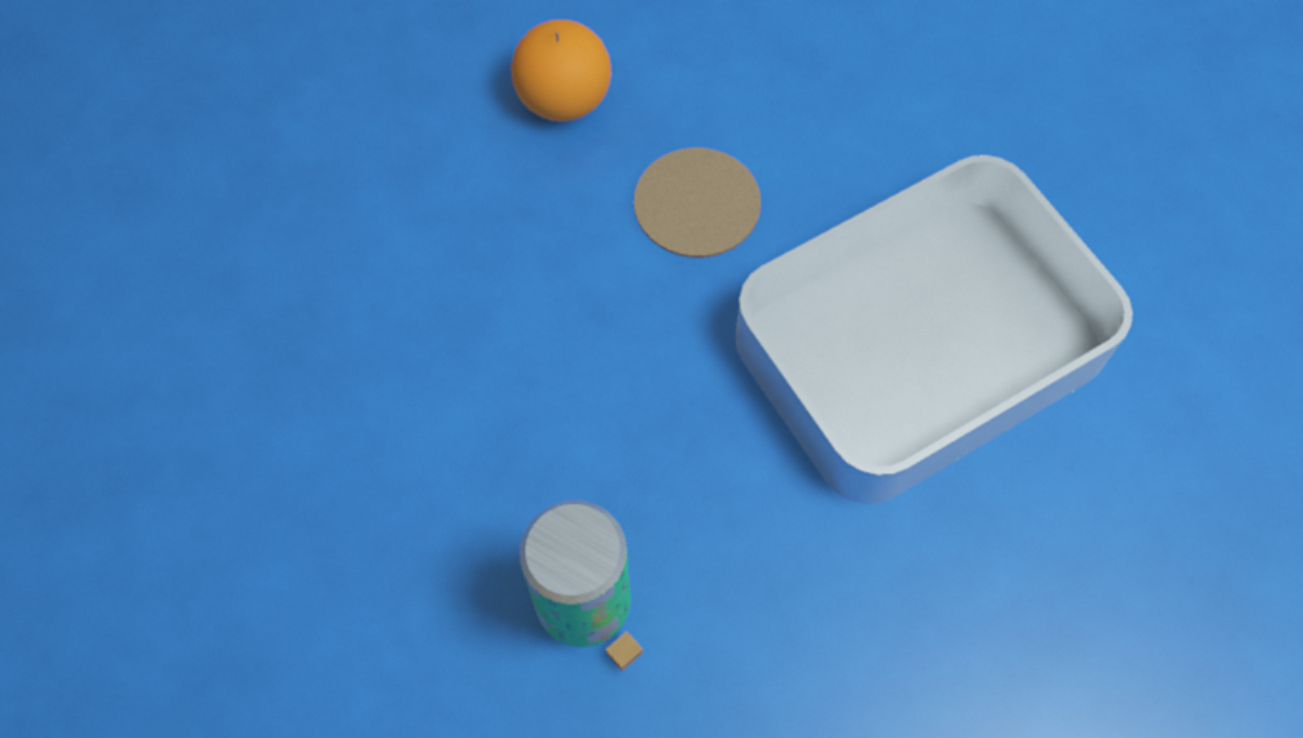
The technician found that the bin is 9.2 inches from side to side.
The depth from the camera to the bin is 35.4 inches.
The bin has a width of 9.2 inches.
